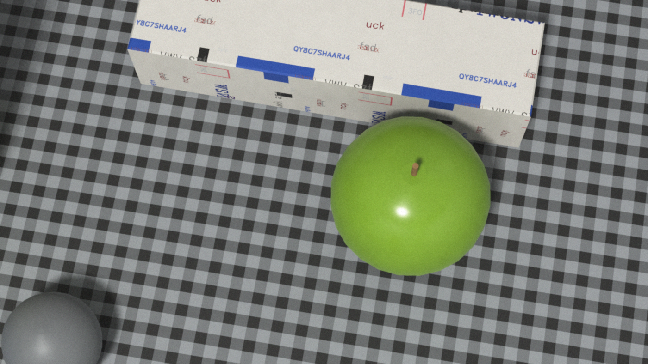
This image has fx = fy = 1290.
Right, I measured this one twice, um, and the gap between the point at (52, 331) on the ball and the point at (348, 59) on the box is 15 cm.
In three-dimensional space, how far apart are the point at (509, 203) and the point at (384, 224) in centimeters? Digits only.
7.5
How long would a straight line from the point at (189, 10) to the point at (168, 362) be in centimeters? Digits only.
13.7
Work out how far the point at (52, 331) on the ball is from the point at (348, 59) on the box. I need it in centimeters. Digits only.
15
